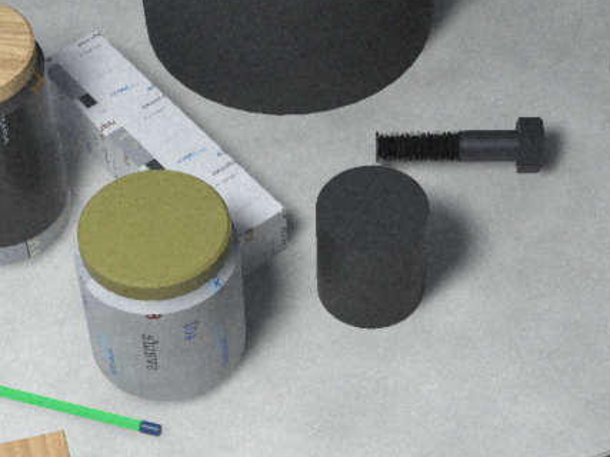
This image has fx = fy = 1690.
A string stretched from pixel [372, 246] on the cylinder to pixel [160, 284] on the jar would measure 0.126 m.
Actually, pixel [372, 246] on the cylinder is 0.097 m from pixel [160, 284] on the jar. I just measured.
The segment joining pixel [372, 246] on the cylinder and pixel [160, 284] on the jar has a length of 0.097 m.
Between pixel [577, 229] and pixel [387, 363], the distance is 0.117 m.
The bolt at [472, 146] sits 0.793 m from the camera.
